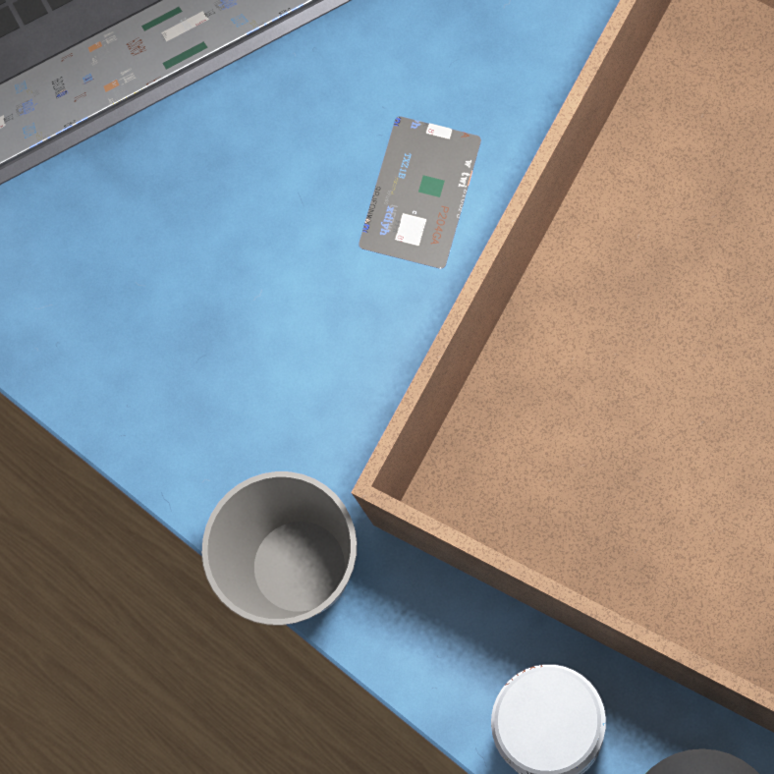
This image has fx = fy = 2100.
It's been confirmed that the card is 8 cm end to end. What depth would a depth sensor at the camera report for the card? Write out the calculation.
Actual size = 8.0 cm (from the question)
Edges: (401, 258), (438, 125)
Size in the image = √((438 − 401)² + (258 − 125)²) = 138 px
Depth = focal length × actual size / size in the image = 2100 × 8.0 / 138 = 121.7 cm
